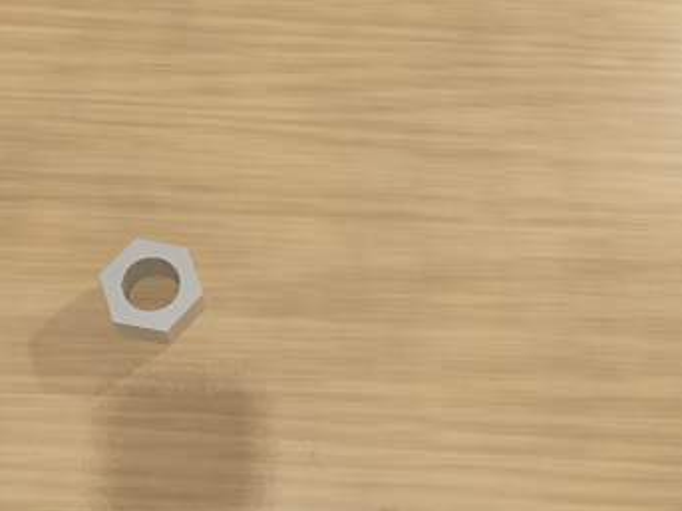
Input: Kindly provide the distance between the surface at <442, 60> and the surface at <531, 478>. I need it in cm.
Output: 18 centimetres
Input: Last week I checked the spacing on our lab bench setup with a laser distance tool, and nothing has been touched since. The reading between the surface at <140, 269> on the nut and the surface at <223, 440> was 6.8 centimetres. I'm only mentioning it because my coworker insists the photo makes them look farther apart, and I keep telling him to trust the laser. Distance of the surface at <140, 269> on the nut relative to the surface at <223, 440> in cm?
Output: 6.8 centimetres
